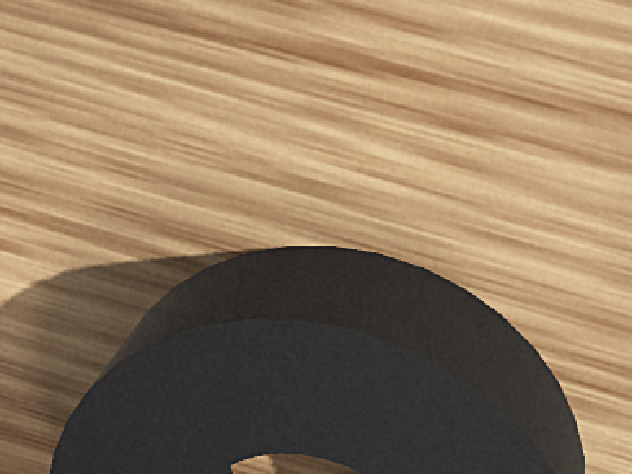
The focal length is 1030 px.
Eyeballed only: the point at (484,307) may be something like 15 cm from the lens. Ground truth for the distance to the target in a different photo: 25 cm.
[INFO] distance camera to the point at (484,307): 13.1 cm
